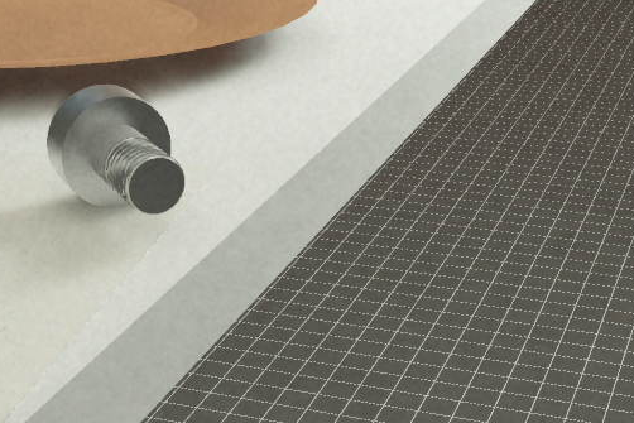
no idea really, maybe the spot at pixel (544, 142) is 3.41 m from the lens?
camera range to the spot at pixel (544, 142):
2.51 m
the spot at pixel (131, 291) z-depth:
0.34 m
